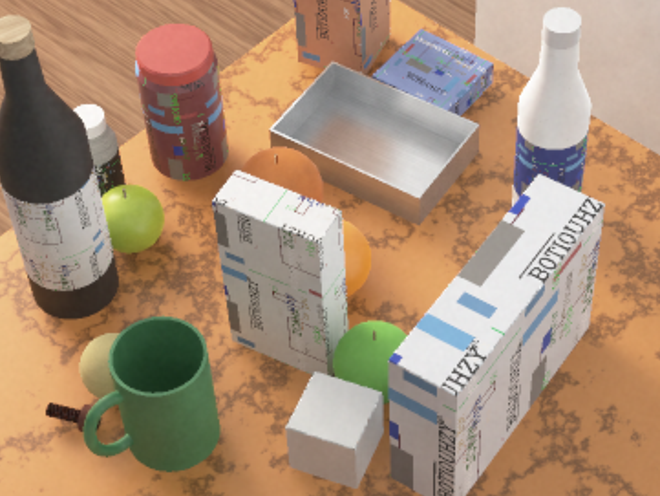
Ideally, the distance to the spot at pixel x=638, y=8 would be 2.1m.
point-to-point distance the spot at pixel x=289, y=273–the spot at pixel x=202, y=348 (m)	0.09
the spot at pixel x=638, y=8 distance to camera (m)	1.77
